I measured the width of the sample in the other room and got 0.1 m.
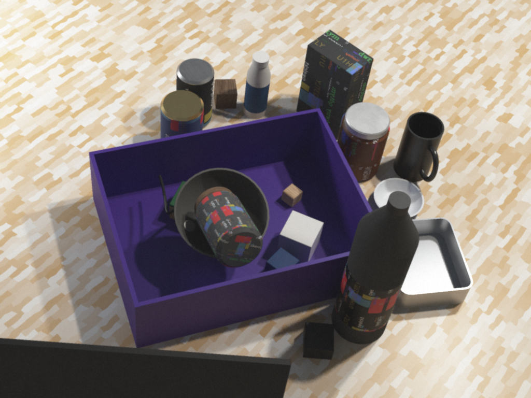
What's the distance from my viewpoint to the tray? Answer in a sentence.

Relative to the camera, the tray sits at a depth of 1.5 m.

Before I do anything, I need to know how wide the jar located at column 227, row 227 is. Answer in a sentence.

The span of the jar located at column 227, row 227 from edge to edge is 0.07 m.

